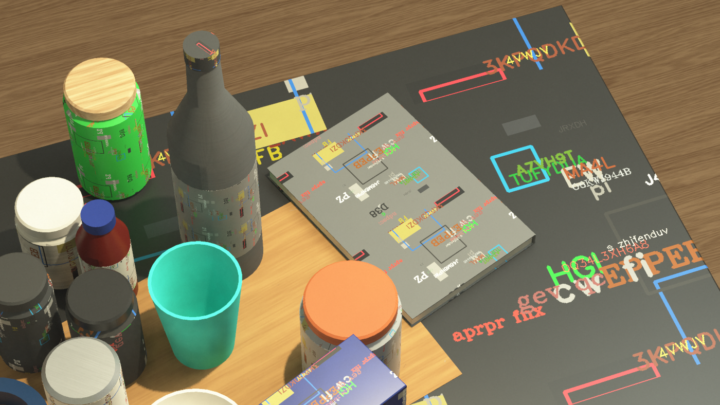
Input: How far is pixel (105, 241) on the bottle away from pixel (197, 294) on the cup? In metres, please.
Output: About 0.1 m.
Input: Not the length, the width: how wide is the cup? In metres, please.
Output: About 0.07 m.
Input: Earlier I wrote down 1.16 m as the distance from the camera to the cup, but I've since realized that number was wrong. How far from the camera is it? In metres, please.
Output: About 1.71 m.
